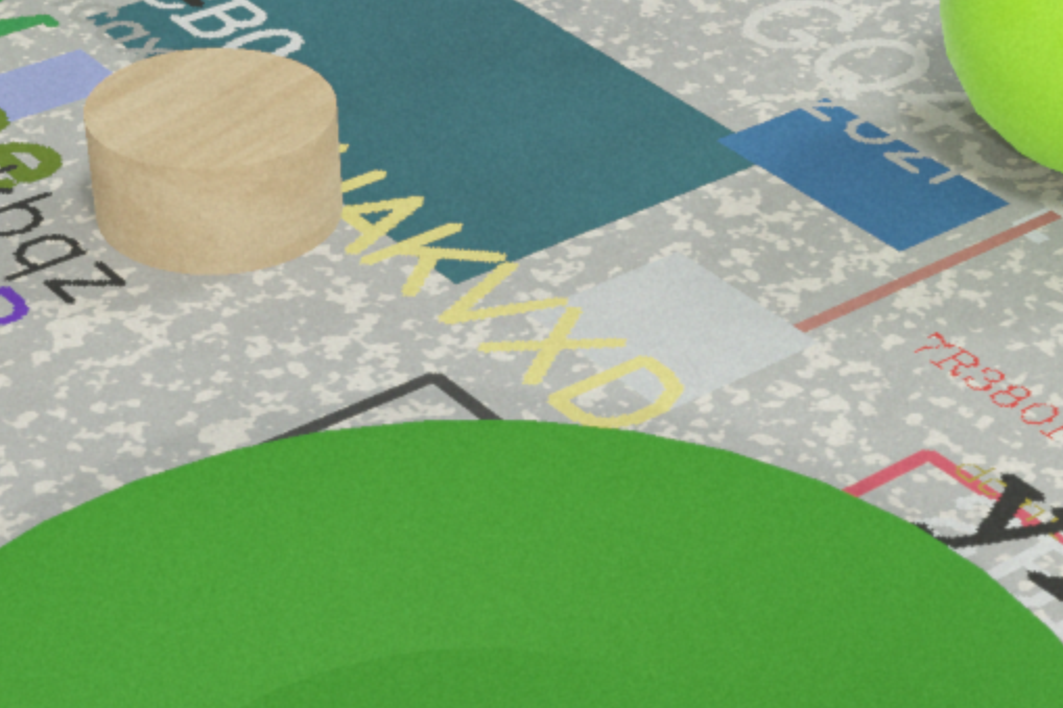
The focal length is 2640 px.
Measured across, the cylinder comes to 1.6 inches.
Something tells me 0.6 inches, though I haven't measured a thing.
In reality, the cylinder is 1.6 inches wide.
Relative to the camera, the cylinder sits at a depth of 17.2 inches.
